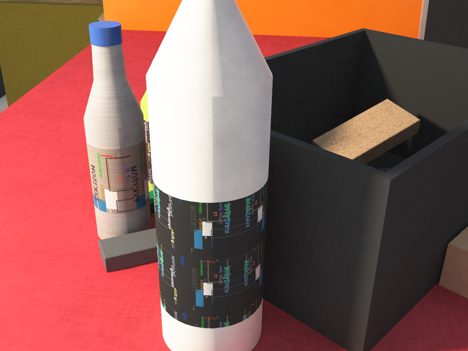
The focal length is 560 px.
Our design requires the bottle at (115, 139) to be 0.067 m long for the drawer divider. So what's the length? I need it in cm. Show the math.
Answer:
Depth ≈ 56.1 cm
Endpoints: (102, 21), (127, 233)
Apparent span = √((127 - 102)² + (233 - 21)²) = 213 px
Real span = depth × apparent span / focal length = 56.1 × 213 / 560 = 21.3 cm
